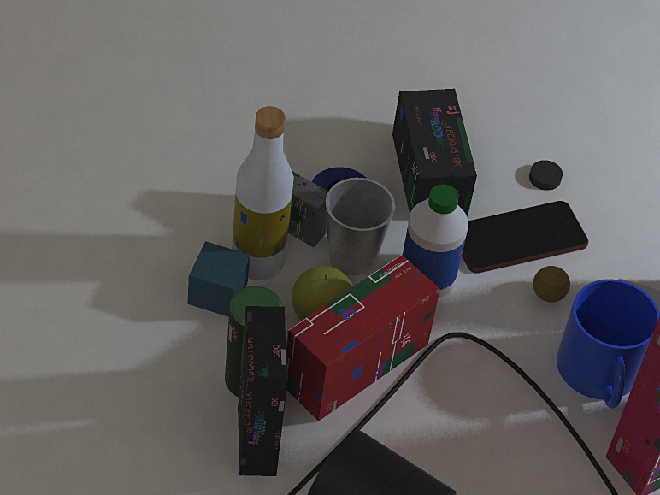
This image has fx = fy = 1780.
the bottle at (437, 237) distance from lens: 1.87 m
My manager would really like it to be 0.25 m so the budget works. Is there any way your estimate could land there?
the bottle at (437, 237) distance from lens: 1.87 m
